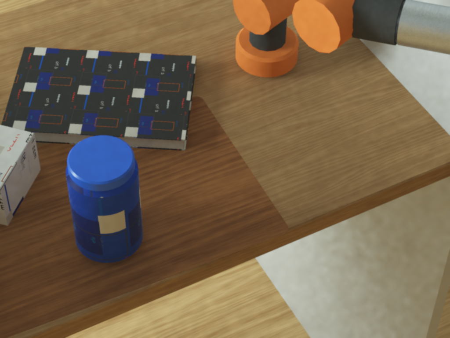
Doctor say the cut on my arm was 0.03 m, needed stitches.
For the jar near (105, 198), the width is 0.078 m.
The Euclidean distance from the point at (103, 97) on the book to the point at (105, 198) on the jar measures 0.283 m.
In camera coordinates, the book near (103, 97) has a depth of 1.404 m.
